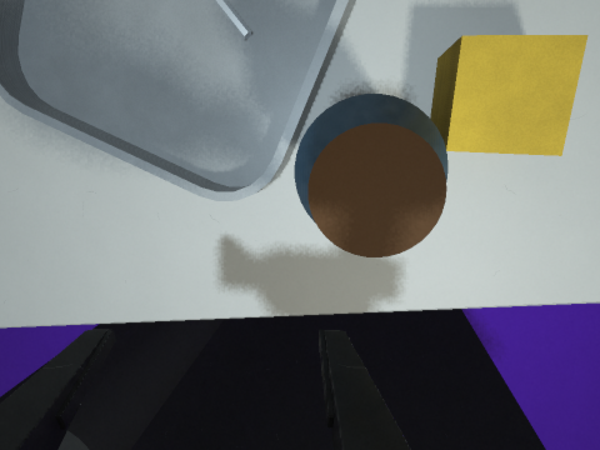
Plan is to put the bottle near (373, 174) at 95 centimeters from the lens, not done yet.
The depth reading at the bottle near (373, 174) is 7.9 centimeters.
